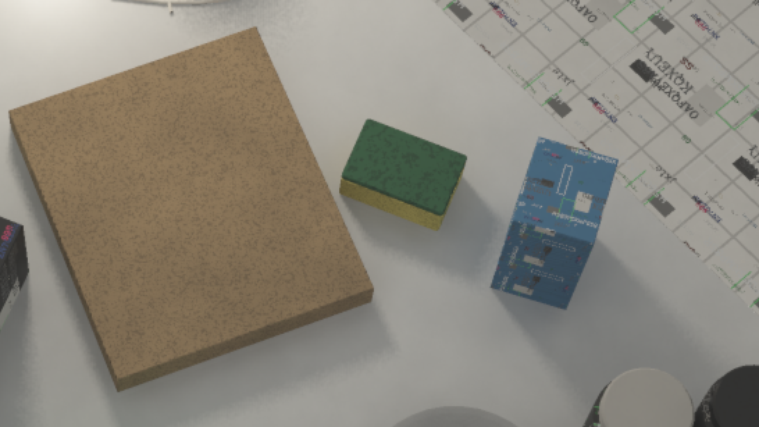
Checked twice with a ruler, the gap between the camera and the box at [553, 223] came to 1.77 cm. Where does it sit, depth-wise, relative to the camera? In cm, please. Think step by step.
1.77 cm can't be right, so I'll go by the picture.
Physical size ≈ 6.6 cm
Edge pixels: (513, 210), (595, 236)
Size in pixels = √((595 - 513)² + (236 - 210)²) = 86 px
Focal length ≈ 2300 px
Depth = focal length × physical size / size in pixels = 2300 × 6.6 / 86 = 176.5 cm
